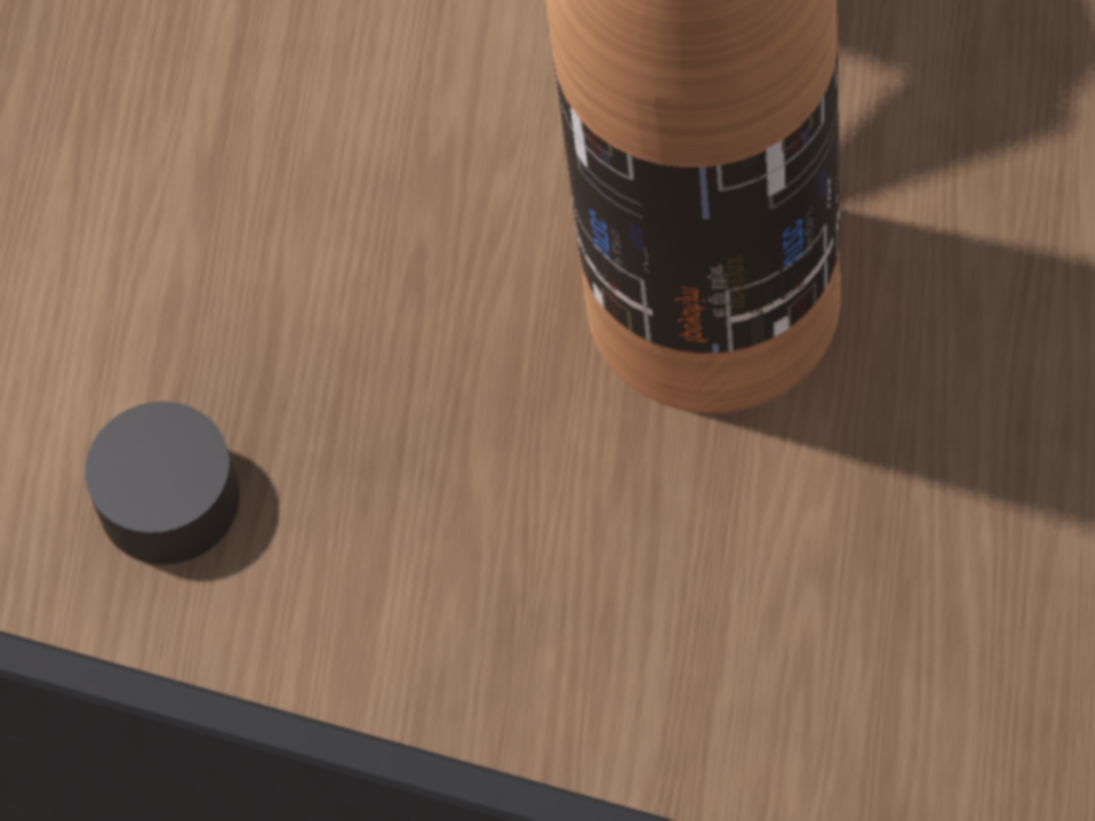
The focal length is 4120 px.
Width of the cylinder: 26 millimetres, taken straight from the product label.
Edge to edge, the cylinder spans 26 millimetres.
